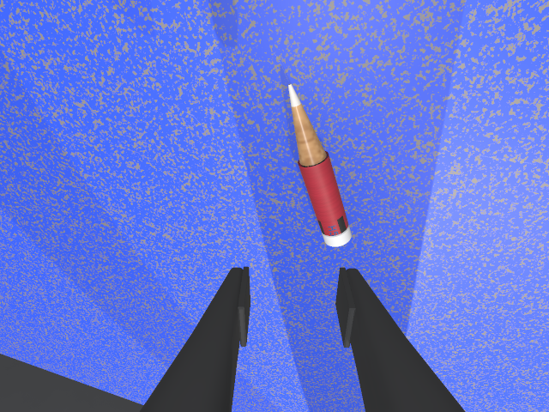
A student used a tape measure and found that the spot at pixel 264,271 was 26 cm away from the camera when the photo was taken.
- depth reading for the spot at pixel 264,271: 26 cm
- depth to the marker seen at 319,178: 18.3 cm
